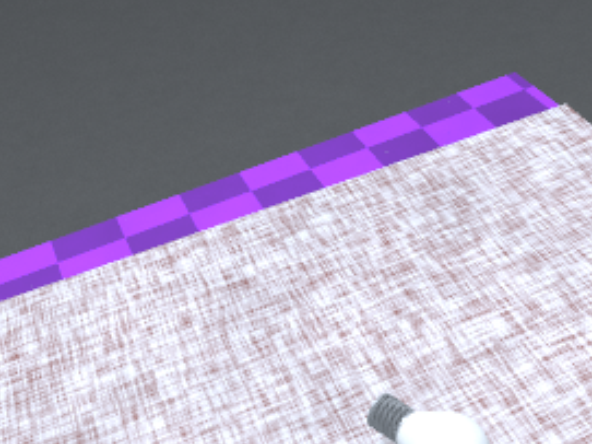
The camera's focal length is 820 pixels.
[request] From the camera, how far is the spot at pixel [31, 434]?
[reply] Around 28.2 centimeters.
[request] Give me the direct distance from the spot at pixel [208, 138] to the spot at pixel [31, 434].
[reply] Around 154.1 centimeters.
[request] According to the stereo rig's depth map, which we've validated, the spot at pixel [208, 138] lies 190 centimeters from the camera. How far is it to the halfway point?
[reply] 95 centimeters.
